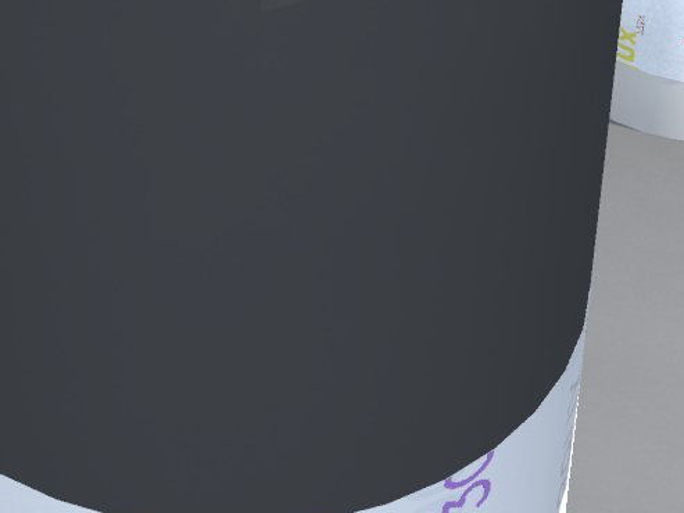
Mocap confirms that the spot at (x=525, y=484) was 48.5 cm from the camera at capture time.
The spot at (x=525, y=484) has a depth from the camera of 48.5 cm.
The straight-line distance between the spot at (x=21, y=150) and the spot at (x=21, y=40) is 1.8 cm.
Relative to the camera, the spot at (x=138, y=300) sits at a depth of 42.9 cm.
